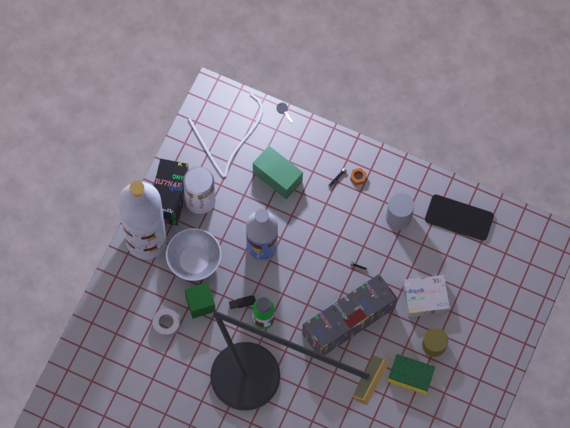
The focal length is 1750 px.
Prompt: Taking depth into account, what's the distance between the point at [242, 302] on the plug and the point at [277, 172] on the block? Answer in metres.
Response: ~0.3 metres

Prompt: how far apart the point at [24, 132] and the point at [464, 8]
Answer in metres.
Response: ~1.29 metres

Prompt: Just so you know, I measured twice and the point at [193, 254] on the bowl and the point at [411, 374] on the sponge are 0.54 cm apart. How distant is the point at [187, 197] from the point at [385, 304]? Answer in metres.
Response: ~0.48 metres

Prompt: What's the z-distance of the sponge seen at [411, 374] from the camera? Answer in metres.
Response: ~3.67 metres

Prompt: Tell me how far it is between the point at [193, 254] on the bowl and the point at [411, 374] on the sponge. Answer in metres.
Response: Roughly 0.54 metres. The 0.54 cm figure must have the wrong number or unit.

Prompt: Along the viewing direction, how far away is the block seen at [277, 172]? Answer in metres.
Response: ~3.8 metres

